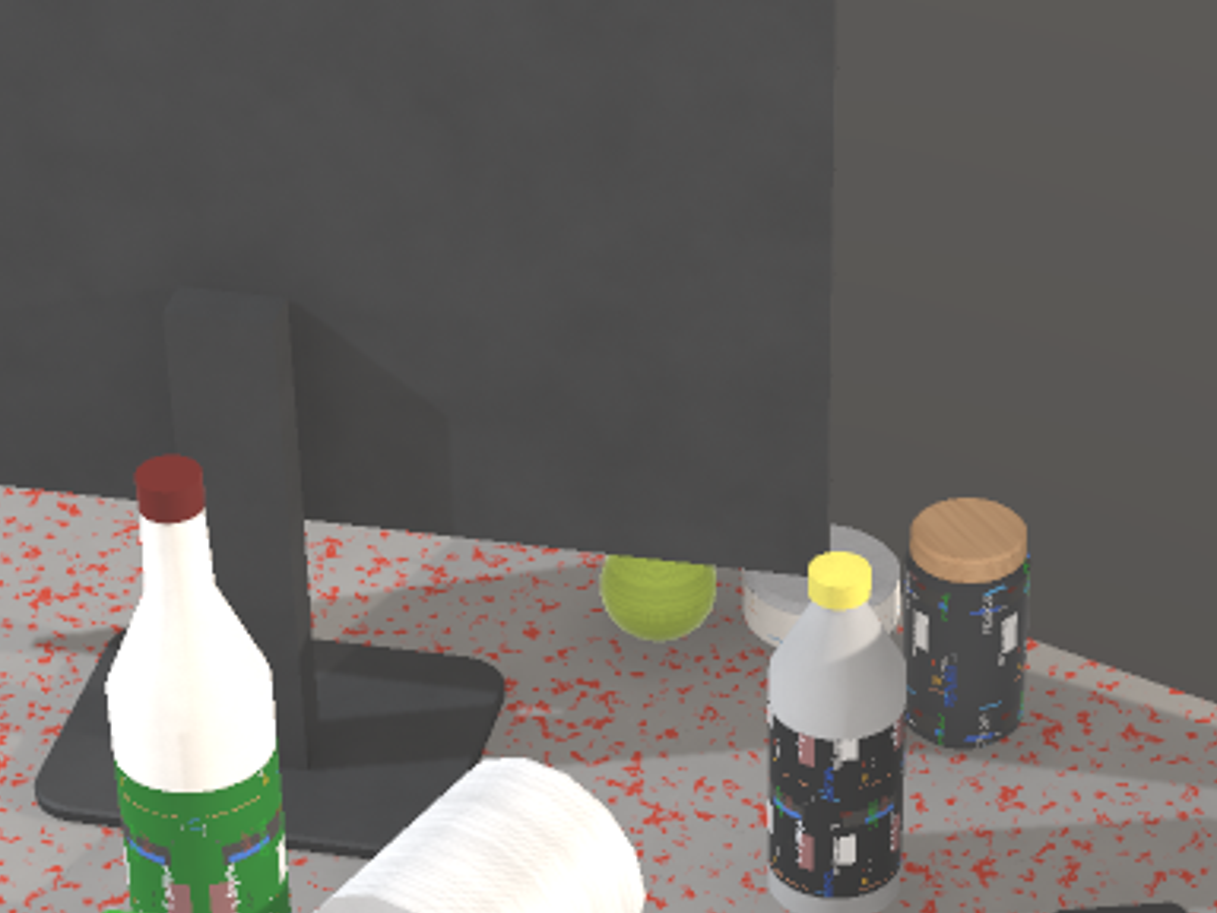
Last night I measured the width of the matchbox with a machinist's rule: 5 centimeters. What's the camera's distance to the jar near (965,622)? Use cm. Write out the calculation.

Physical span ≈ 6.2 cm
Edges: (904, 622), (1025, 622)
Span in the image = 1025 − 904 = 121 px
Focal length ≈ 4270 px
Depth = focal length × physical span ÷ span in the image = 4270 × 6.2 ÷ 121 = 218.8 cm
